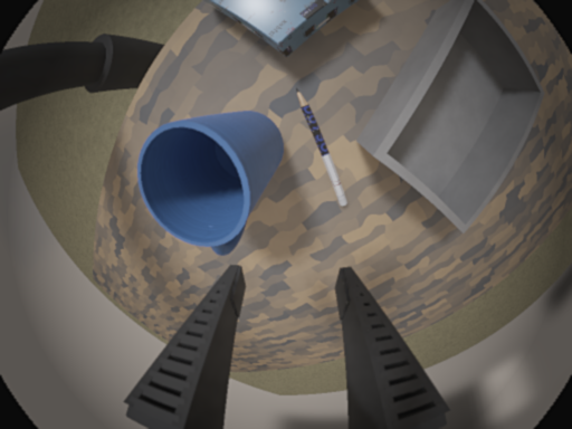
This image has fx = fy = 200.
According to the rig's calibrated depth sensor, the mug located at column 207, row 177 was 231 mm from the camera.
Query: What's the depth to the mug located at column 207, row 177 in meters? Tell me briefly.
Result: The camera is separated from the mug located at column 207, row 177 by 0.231 m.
